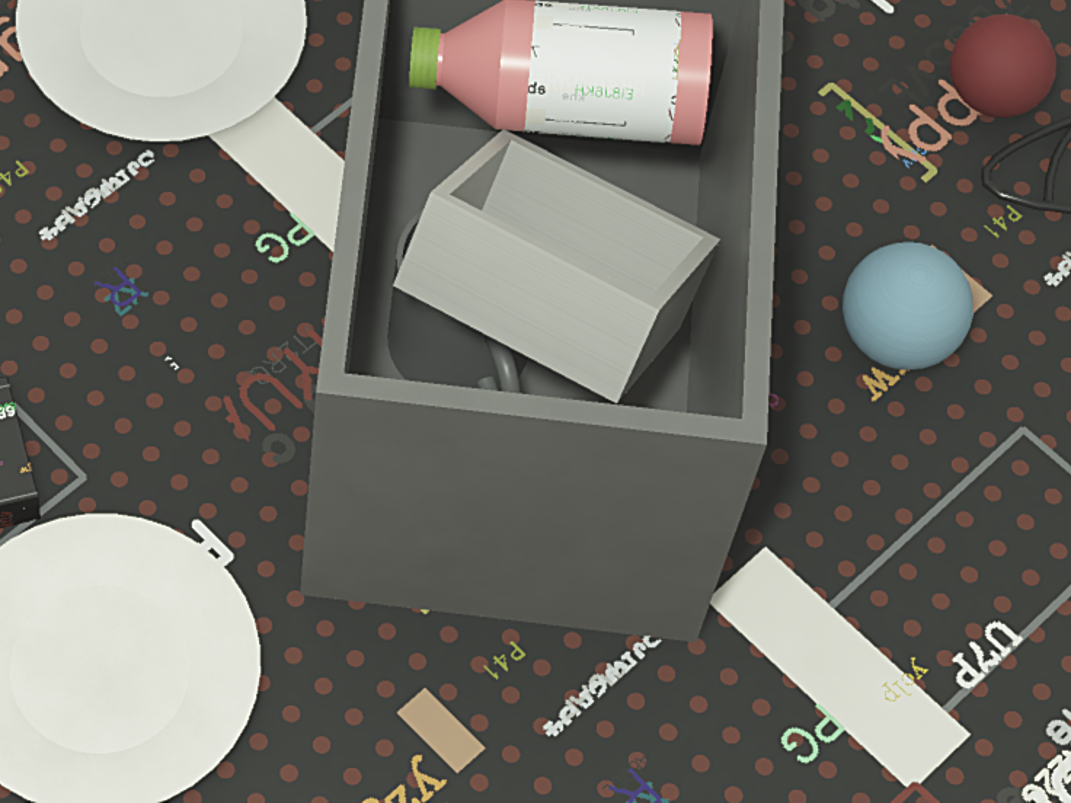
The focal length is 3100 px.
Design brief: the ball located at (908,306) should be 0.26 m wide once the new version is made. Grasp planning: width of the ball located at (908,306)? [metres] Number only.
0.07
